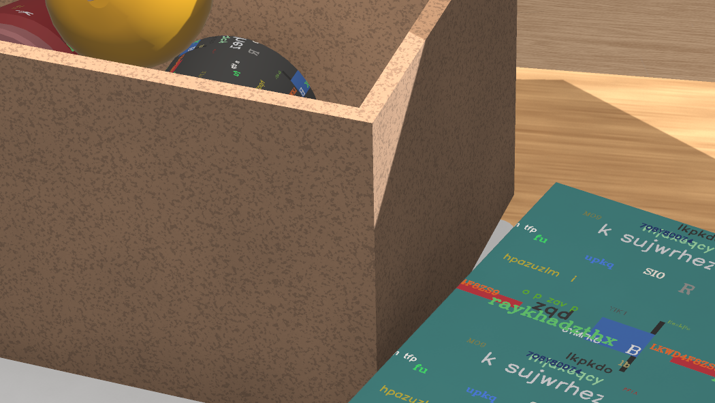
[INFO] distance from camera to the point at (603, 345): 1.3 meters
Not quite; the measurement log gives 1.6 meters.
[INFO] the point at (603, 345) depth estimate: 1.6 meters
